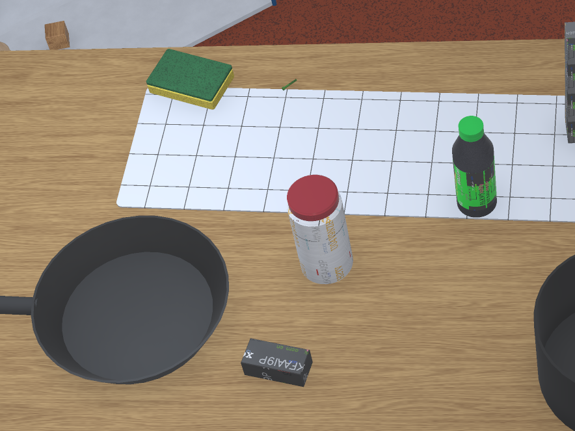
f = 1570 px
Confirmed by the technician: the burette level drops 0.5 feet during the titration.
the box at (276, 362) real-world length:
0.3 feet
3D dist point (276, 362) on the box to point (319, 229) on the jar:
0.5 feet
